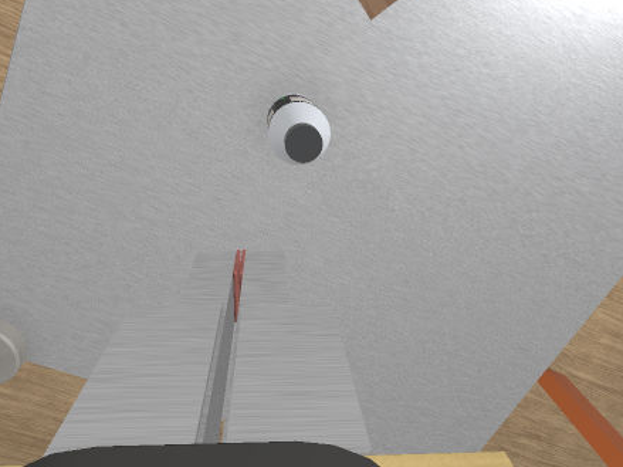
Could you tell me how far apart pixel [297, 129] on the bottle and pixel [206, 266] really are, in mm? 203 millimetres
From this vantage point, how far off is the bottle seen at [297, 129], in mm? 309 millimetres
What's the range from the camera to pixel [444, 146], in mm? 460 millimetres
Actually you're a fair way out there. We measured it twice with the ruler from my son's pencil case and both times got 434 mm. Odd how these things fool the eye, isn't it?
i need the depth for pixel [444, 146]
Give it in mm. 434 millimetres
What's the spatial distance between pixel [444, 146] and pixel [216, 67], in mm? 248 millimetres
